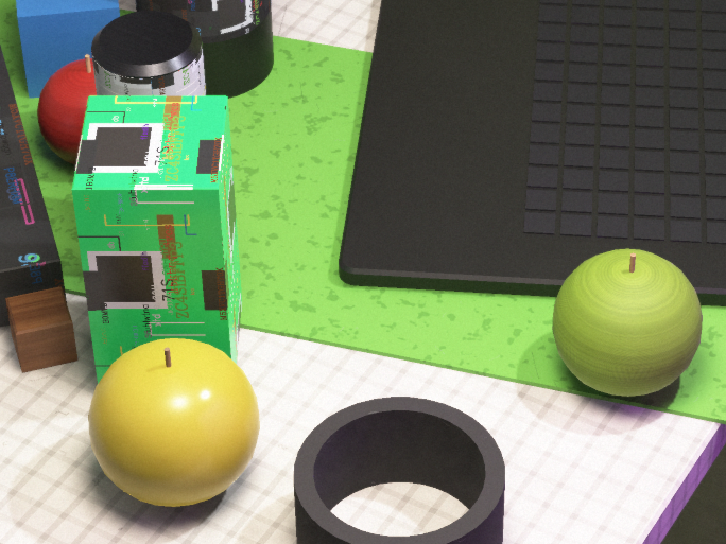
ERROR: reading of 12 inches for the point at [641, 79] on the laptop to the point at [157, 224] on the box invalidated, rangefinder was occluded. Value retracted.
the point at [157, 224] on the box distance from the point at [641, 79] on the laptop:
14 inches
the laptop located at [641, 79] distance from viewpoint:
48.6 inches
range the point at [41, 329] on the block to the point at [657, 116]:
14.4 inches
